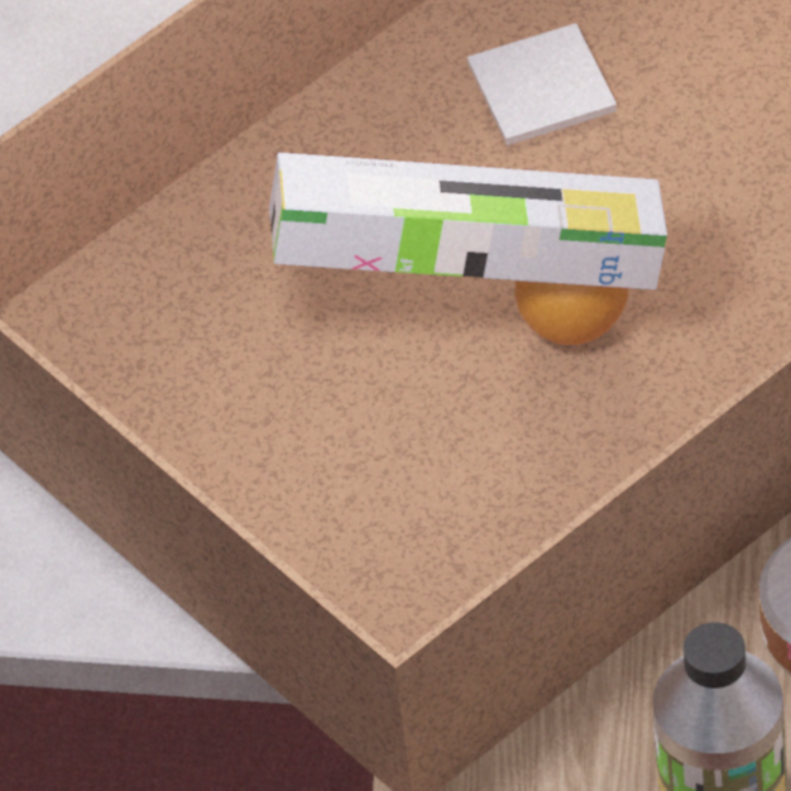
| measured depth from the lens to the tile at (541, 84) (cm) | 351 |
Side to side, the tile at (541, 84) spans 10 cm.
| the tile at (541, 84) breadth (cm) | 10 |
